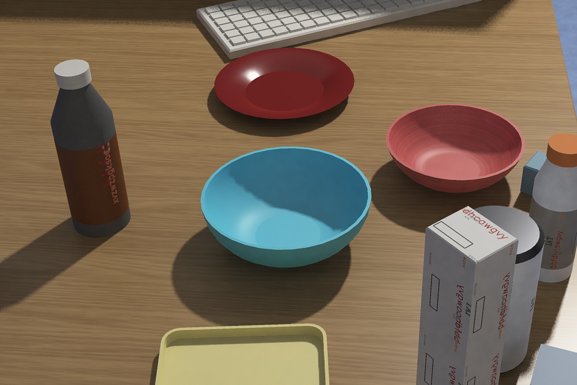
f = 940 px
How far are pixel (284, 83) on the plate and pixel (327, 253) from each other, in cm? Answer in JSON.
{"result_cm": 34.5}
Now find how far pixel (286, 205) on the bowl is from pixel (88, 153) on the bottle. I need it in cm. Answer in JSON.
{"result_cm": 19.6}
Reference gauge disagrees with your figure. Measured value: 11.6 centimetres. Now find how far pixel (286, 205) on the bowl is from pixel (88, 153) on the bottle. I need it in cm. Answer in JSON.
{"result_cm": 11.6}
